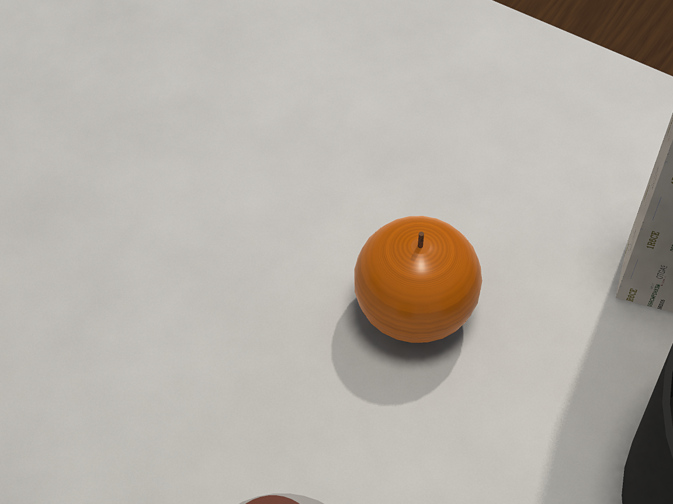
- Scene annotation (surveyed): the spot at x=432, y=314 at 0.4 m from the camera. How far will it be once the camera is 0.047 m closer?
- 0.353 m
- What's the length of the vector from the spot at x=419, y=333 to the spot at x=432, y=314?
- Approximately 0.011 m
